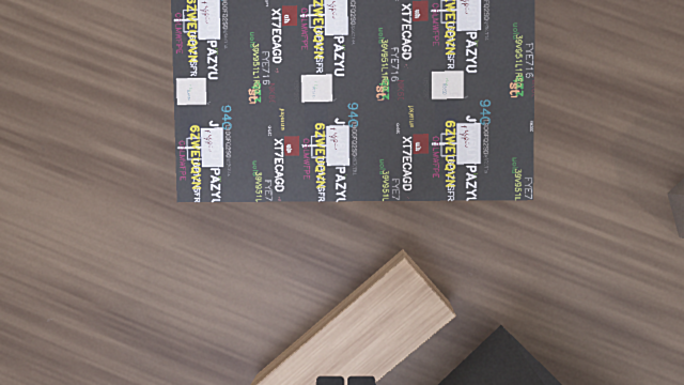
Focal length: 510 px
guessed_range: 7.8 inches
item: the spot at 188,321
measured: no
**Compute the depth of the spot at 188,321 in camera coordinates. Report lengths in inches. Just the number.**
10.6

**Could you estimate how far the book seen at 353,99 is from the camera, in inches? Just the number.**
9.5

